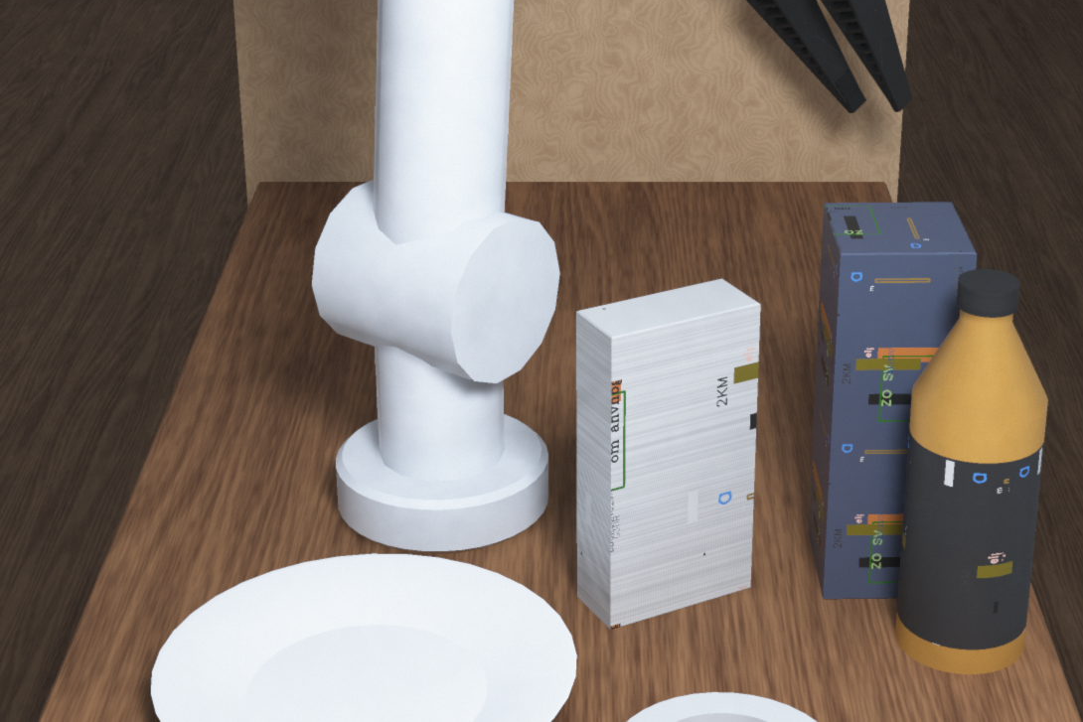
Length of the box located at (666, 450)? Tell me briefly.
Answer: About 178 millimeters, I think.
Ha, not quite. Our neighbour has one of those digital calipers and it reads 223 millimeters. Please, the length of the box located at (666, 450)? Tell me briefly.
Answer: 223 millimeters.
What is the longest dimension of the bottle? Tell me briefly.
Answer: 267 millimeters.
